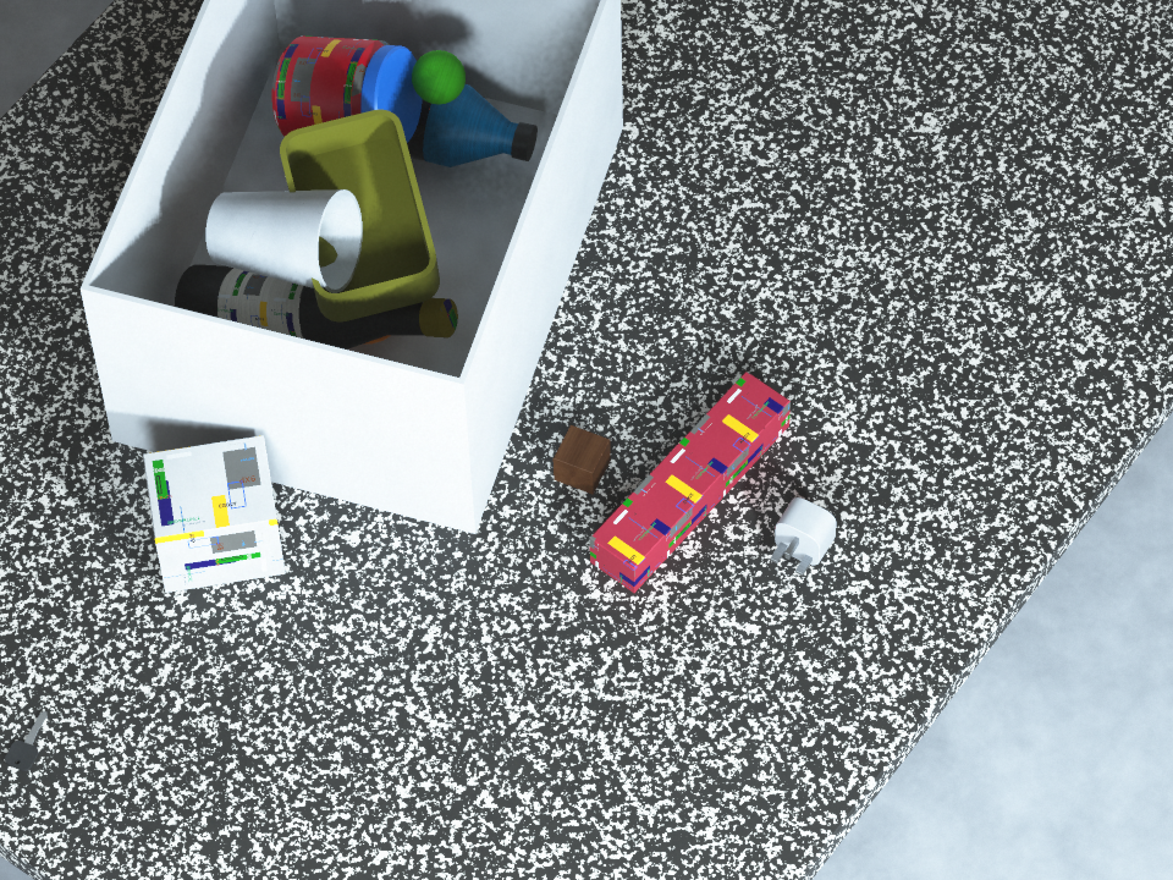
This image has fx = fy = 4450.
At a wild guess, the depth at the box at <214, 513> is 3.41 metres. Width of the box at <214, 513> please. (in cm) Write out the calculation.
Depth ≈ 337.3 cm
Edge pixels: (153, 523), (274, 504)
Apparent size = sqrt((274 - 153)^2 + (523 - 504)^2) = 122 px
True size = depth * apparent size / focal length = 337.3 * 122 / 4450 = 9.2 cm
